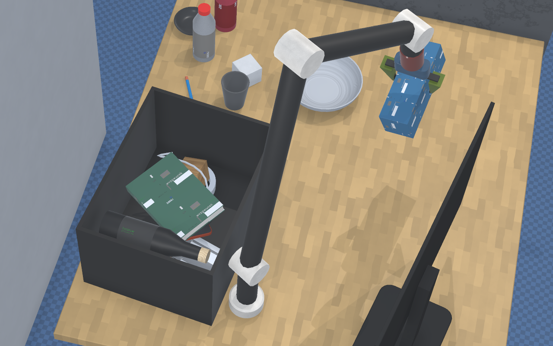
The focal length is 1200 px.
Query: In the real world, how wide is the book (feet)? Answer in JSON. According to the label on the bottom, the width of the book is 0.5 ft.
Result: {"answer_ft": 0.5}
